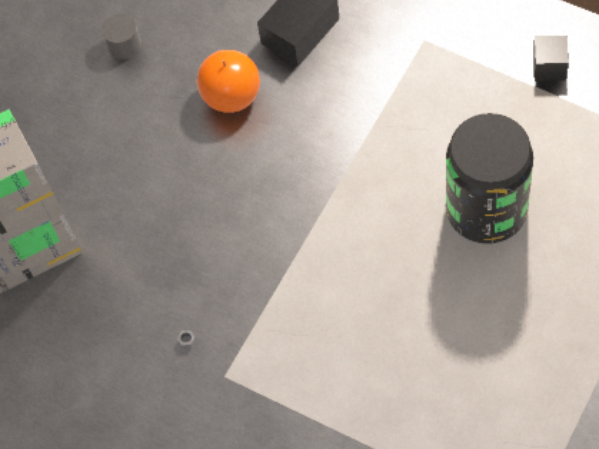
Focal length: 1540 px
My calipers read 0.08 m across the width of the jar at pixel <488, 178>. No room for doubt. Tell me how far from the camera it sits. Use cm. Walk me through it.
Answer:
True size = 8.0 cm (given)
Edges: (446, 178), (531, 178)
Size in pixels = 531 - 446 = 85 px
Depth = focal length * true size / size in pixels = 1540 * 8.0 / 85 = 144.9 cm
